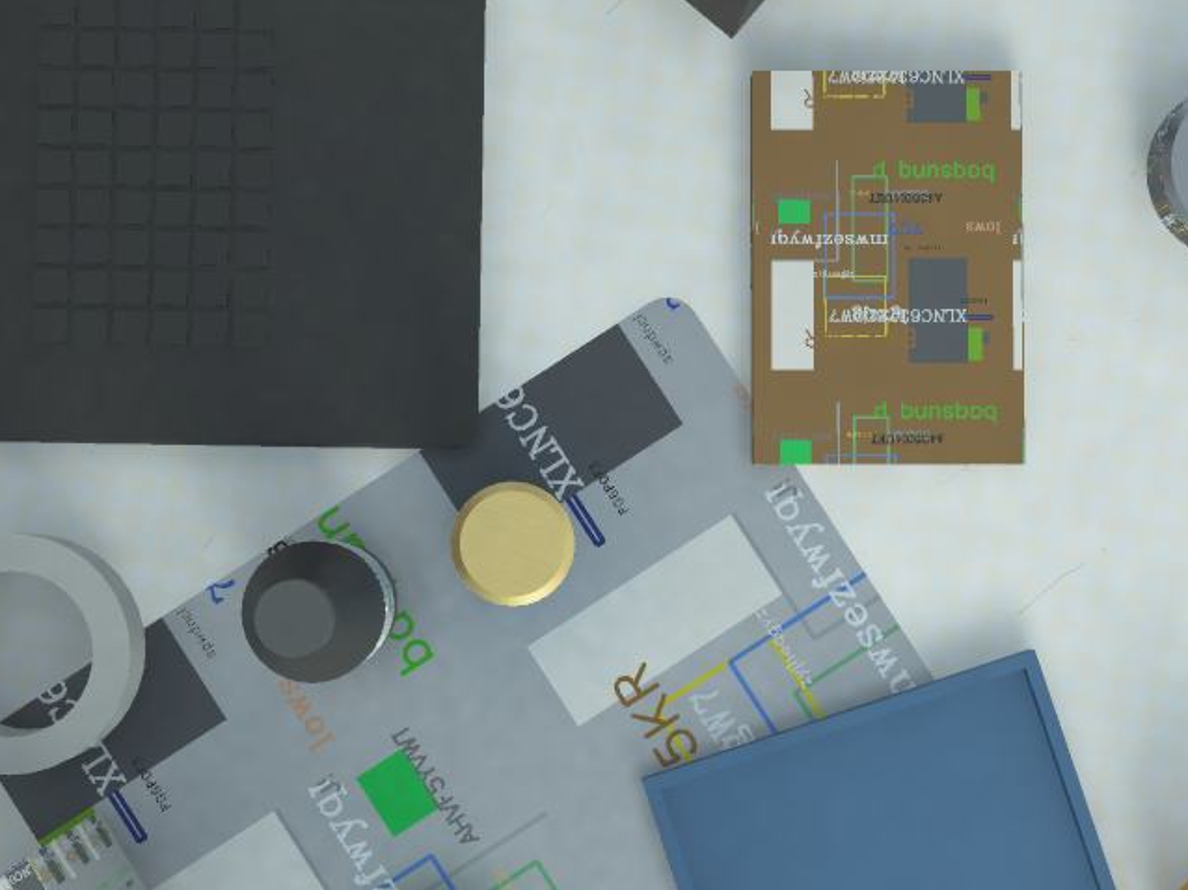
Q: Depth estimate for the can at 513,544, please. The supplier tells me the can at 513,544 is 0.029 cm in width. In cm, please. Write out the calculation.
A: 0.029 cm can't be right, so I'll go by the picture.
Actual size: about 5.2 cm
Edge pixels: (451, 543), (574, 543)
Apparent size = 574 - 451 = 123 px
Focal length: about 2550 px
Distance = focal length * actual size / apparent size = 2550 * 5.2 / 123 = 107.8 cm
